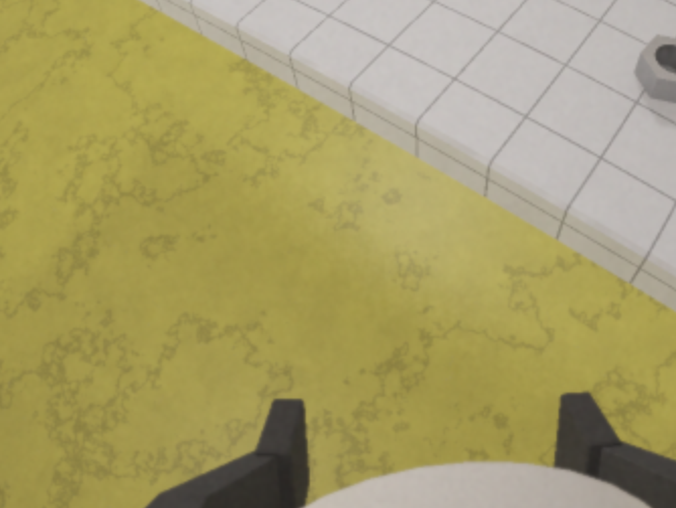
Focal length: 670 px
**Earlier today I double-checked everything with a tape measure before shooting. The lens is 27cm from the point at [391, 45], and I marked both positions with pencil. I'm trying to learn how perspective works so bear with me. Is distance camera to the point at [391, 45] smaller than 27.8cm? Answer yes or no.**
Yes

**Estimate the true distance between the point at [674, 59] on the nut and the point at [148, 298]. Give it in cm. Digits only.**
86.5

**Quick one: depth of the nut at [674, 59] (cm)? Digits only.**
24.4

